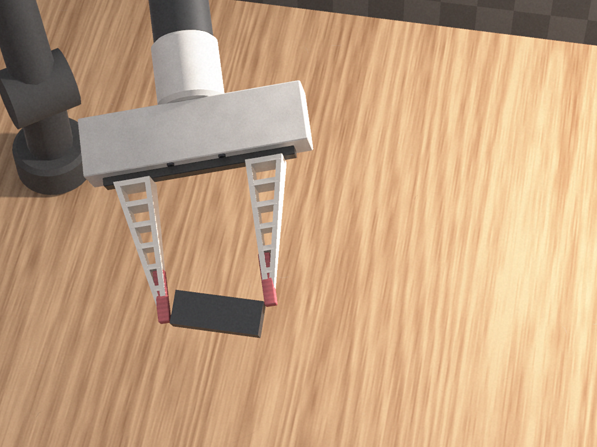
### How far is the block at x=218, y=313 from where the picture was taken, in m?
1.024m

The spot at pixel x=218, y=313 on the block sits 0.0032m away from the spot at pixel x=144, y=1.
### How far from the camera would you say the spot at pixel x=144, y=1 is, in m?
1.56m

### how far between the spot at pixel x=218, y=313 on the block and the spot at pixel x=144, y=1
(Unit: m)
About 0.609m, going by the photo. Is 0.0032m a typo?

